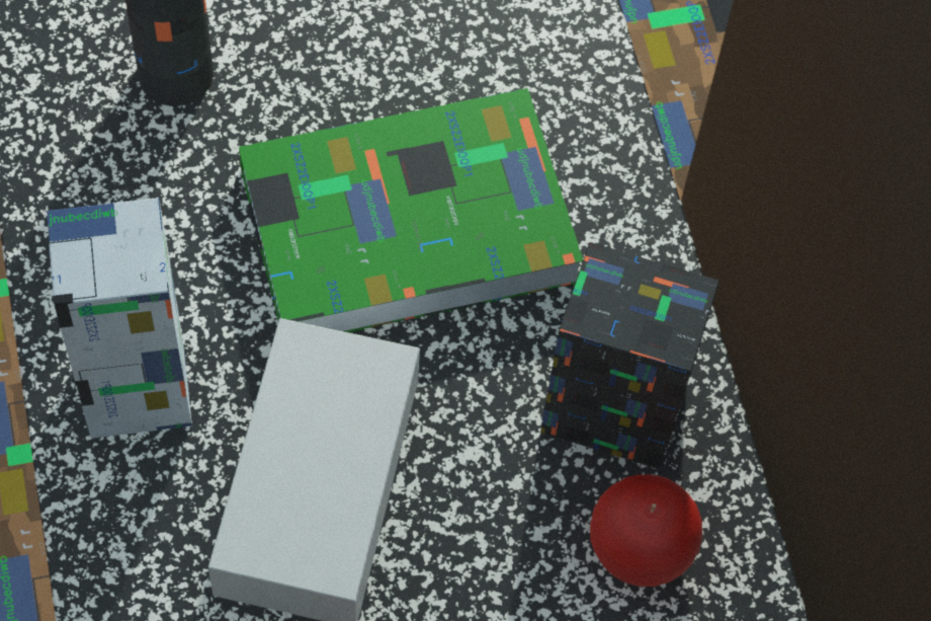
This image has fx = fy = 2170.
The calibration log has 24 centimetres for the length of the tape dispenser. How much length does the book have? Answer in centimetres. 23 centimetres
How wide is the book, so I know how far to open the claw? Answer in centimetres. 16 centimetres
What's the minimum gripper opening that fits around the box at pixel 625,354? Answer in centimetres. 9 centimetres
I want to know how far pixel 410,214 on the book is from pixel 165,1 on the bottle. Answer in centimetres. 24 centimetres
